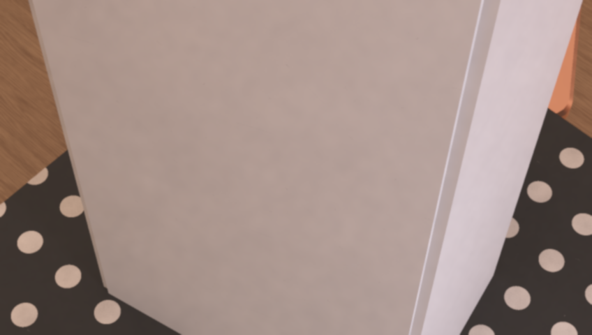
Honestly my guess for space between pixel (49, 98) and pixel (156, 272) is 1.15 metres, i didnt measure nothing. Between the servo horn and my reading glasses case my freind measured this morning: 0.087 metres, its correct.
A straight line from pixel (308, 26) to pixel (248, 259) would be 0.31 metres long.
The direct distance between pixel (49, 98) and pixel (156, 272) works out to 1.31 metres.
